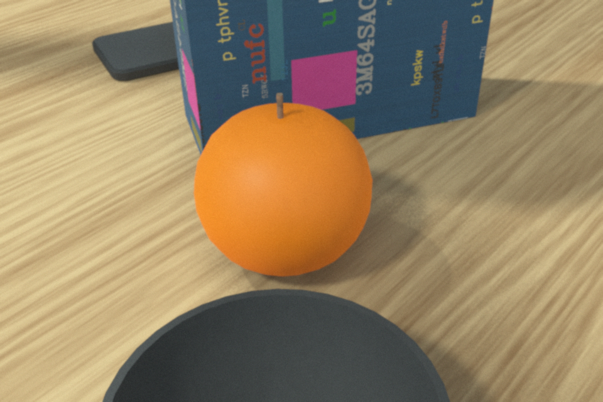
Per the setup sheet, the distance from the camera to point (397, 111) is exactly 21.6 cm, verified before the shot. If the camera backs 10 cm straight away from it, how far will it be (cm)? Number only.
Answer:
31.6
